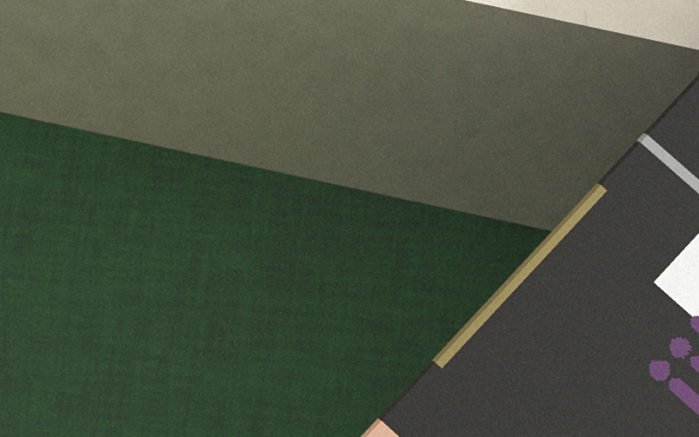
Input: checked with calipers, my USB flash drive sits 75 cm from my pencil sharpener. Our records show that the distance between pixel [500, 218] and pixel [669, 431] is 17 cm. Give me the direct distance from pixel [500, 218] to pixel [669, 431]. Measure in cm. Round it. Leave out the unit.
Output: 17
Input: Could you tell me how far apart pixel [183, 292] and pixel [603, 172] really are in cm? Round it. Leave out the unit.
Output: 9
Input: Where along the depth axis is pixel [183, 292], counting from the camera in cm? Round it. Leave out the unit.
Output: 60
